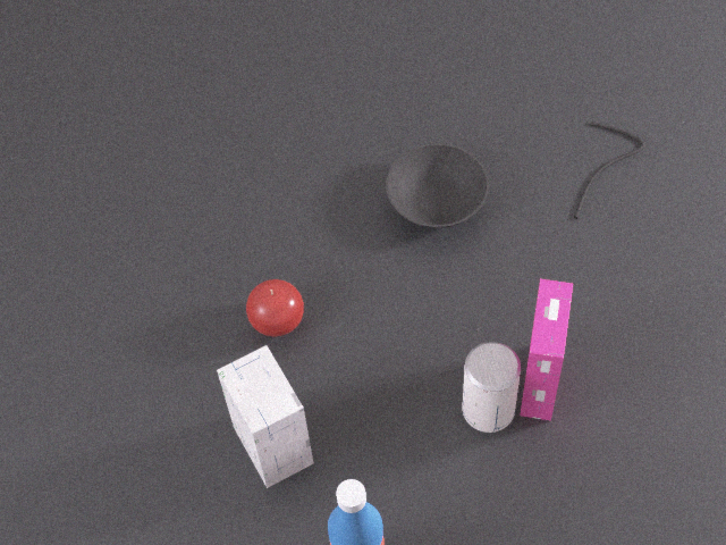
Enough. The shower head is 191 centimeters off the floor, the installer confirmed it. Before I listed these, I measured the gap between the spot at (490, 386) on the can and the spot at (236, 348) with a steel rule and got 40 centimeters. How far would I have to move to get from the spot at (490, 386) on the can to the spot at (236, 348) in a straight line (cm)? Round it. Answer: 40 centimeters
